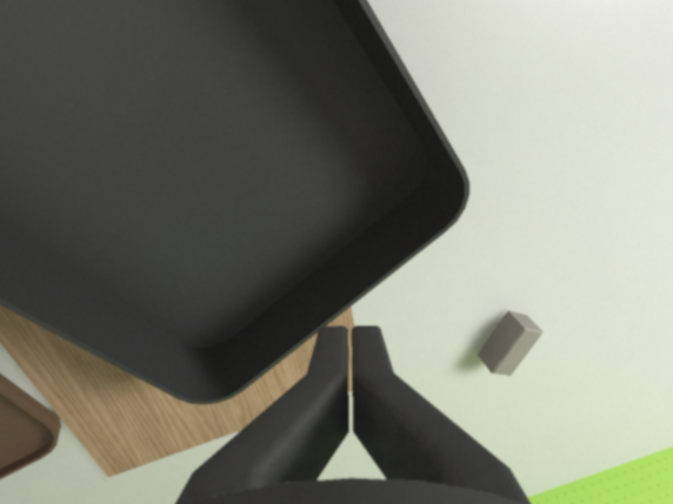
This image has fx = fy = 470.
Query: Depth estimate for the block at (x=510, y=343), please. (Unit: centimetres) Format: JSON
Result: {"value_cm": 39.7}
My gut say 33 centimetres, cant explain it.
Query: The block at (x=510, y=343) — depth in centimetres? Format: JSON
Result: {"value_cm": 39.7}
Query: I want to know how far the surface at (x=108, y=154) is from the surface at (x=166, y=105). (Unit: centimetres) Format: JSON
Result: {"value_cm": 3.9}
